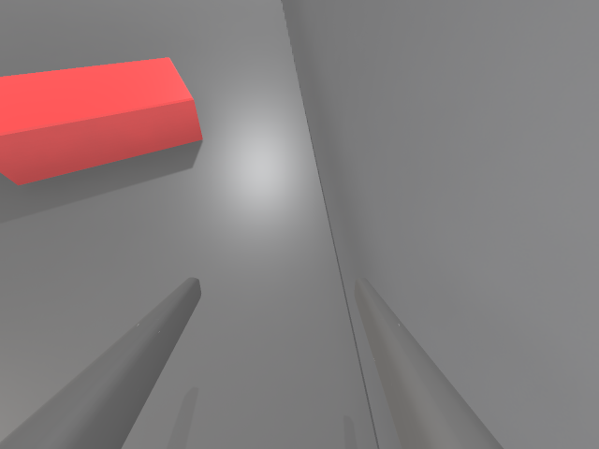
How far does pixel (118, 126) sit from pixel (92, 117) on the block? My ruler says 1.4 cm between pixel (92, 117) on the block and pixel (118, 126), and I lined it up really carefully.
1.4 cm, going by the figure you gave.
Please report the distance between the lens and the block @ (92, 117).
15 cm.
